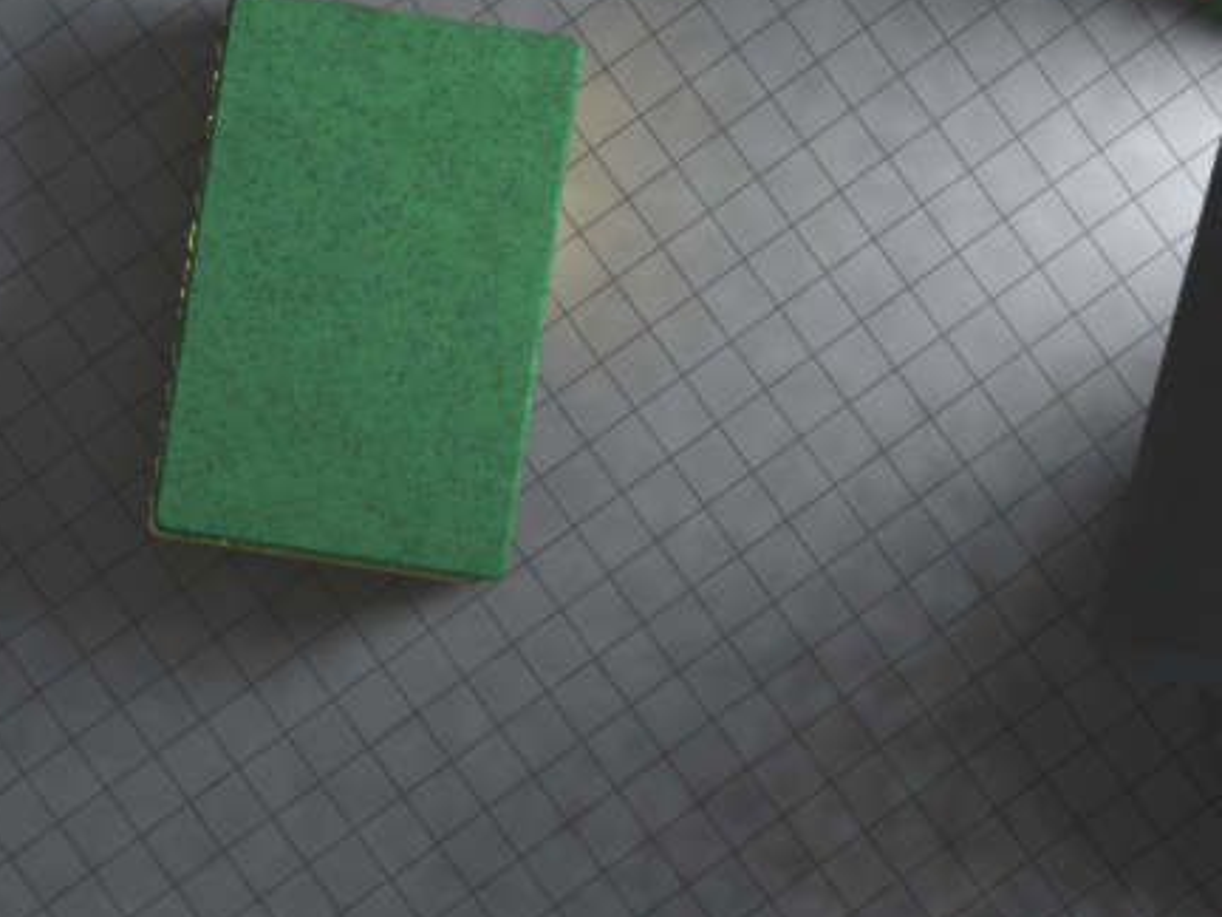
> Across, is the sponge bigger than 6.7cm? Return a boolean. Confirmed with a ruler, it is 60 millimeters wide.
False
